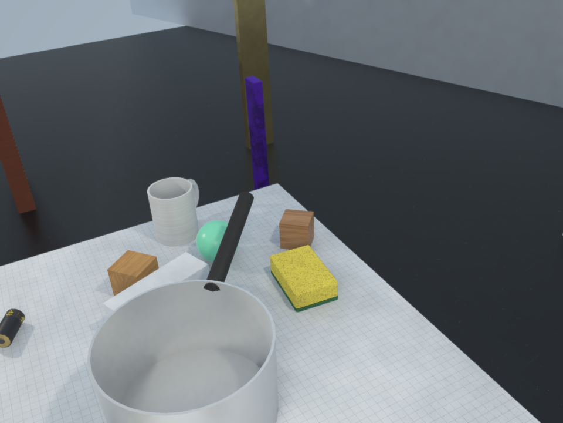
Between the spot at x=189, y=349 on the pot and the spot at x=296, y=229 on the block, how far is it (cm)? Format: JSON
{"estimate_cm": 26.5}
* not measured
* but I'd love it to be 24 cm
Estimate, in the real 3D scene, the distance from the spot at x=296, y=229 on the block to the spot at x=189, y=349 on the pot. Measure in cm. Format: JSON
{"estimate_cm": 26.5}
